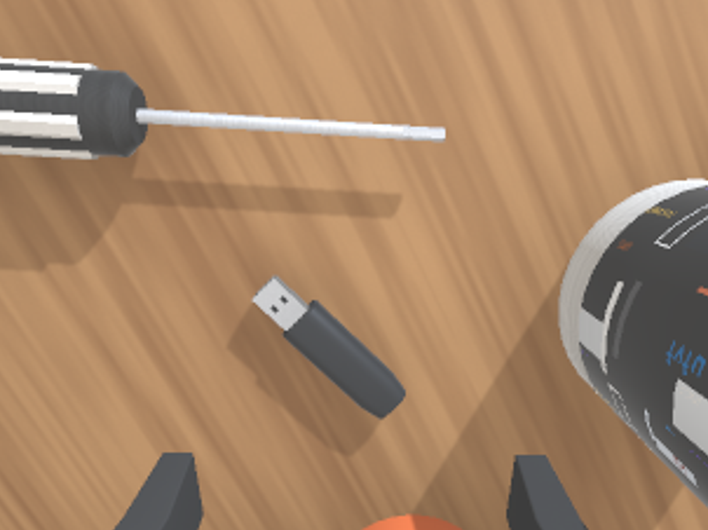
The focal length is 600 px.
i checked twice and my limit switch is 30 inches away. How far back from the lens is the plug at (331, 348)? approx. 6 inches
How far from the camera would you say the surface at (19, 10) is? approx. 5.7 inches
